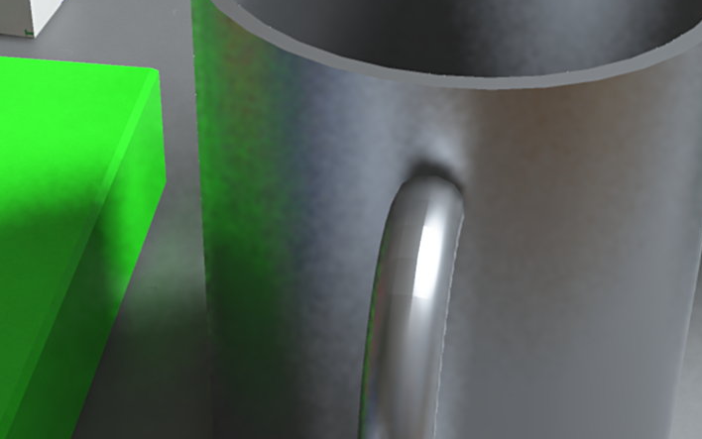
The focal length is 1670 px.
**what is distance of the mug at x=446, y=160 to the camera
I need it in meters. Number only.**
0.225

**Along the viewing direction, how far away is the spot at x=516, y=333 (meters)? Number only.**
0.243

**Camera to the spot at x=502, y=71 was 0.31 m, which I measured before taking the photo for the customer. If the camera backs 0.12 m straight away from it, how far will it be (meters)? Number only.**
0.43

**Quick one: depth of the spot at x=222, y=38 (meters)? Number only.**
0.237

